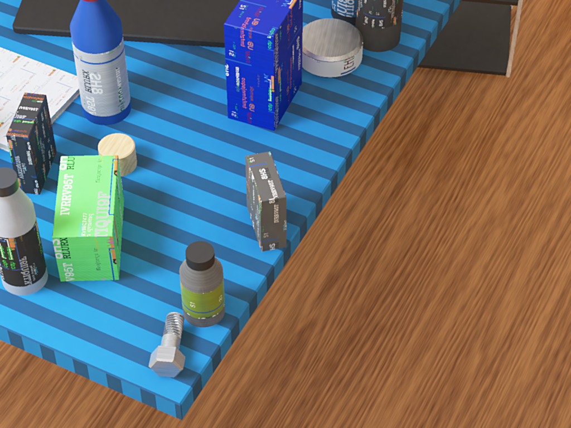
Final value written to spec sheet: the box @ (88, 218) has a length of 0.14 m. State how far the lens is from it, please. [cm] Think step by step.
Actual span ≈ 14.0 cm (given)
Edges: (84, 280), (92, 155)
Span in pixels = √((92 − 84)² + (280 − 155)²) = 125 px
Focal length ≈ 1300 px
Distance from the camera = focal length × actual span ÷ span in pixels = 1300 × 14.0 ÷ 125 = 145.6 cm
